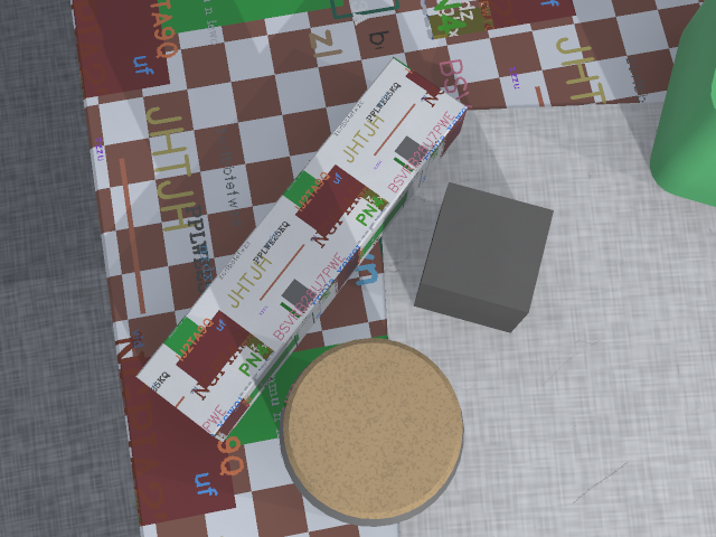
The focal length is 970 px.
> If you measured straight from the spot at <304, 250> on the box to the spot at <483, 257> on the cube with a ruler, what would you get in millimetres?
81
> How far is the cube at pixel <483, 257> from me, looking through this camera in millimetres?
431
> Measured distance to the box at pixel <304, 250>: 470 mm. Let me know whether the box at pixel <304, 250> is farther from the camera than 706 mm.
Nope.
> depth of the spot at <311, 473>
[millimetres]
343
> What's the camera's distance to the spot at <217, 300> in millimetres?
463
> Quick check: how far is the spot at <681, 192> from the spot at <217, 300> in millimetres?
249
